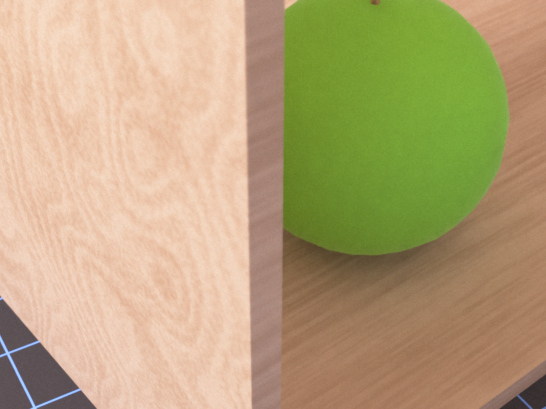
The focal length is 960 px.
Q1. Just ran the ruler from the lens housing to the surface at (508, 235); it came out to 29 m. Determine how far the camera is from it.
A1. About 28.6 cm, going by the photo. Is 29 m a typo?

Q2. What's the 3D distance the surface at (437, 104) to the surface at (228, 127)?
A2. 11 cm

